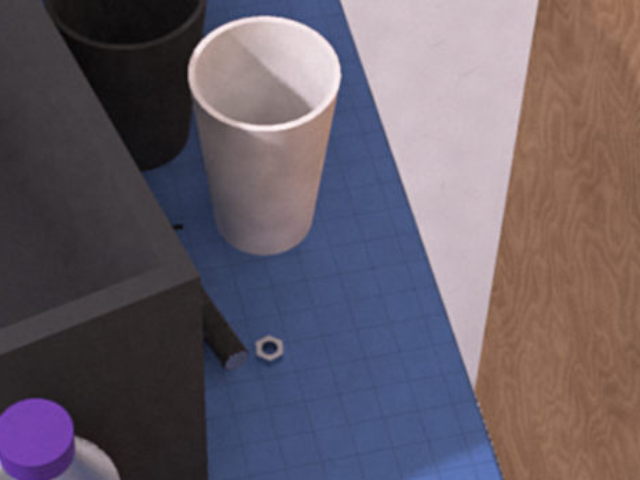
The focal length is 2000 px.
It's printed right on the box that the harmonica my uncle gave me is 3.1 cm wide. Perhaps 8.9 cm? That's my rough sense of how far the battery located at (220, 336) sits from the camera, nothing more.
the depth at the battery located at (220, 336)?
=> ~96.8 cm
